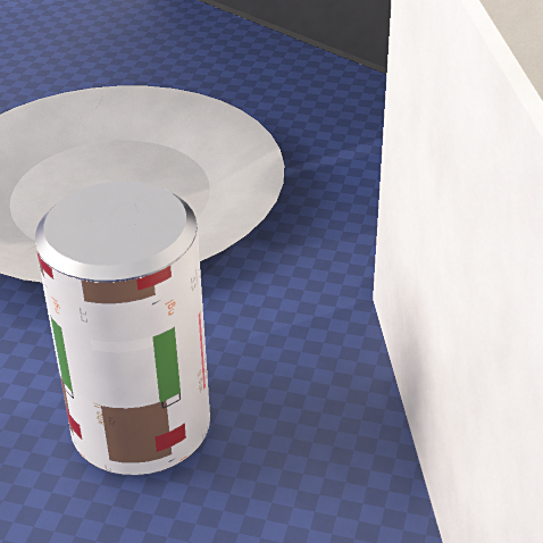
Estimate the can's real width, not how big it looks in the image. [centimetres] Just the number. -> 6.3
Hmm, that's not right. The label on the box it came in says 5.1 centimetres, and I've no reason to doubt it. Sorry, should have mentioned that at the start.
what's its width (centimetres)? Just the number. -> 5.1
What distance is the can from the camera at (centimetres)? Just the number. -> 34
